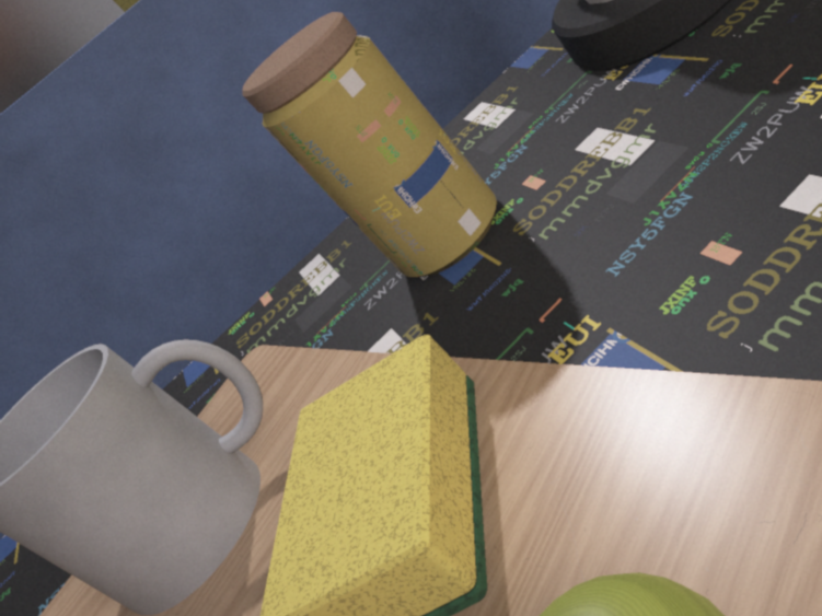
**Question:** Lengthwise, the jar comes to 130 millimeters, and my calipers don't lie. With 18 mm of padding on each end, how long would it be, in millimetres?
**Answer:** 166 mm

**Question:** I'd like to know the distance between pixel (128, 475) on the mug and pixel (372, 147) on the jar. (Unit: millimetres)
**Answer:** ~167 mm

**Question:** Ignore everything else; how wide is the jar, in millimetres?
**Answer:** ~61 mm

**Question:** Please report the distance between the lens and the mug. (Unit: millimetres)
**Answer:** ~320 mm

